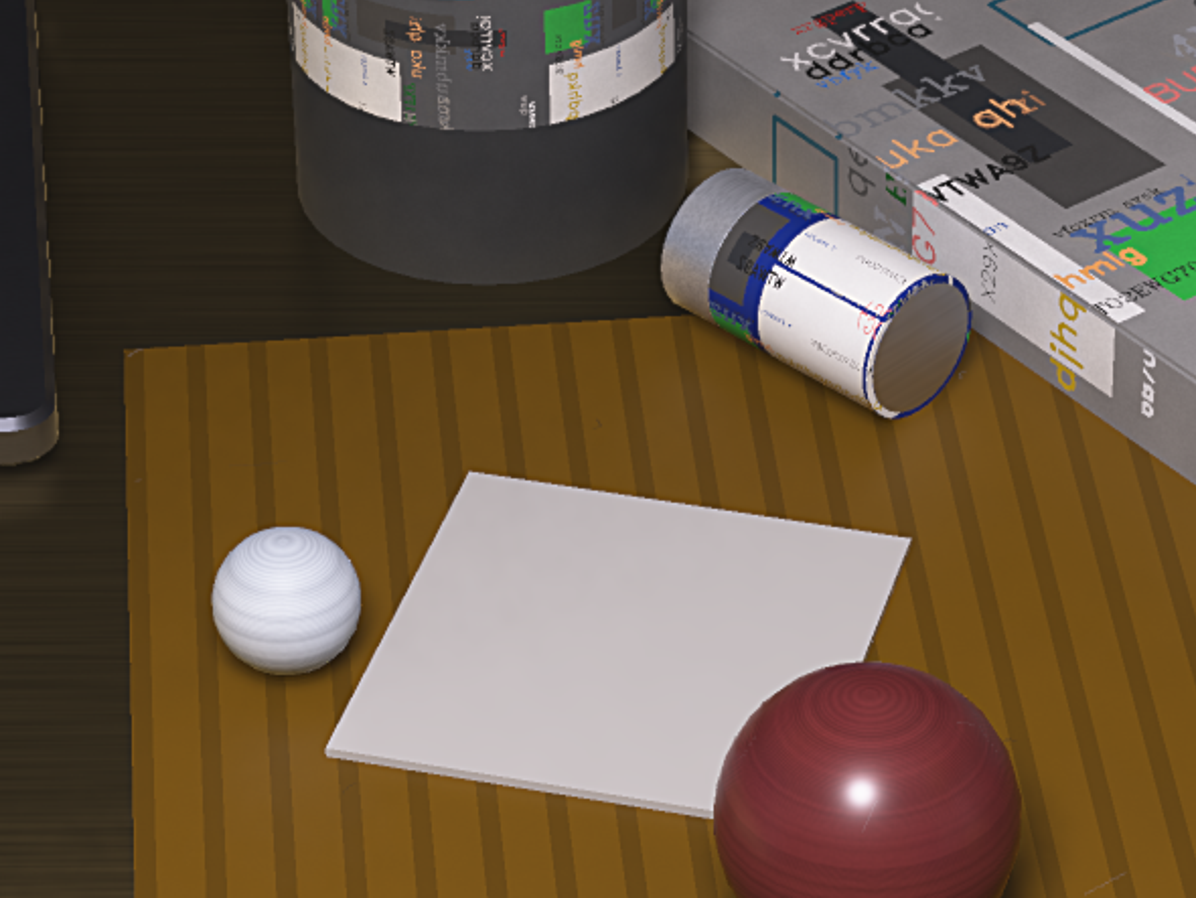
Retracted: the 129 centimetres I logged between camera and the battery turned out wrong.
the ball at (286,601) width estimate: 3 centimetres
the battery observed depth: 116 centimetres
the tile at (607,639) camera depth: 110 centimetres
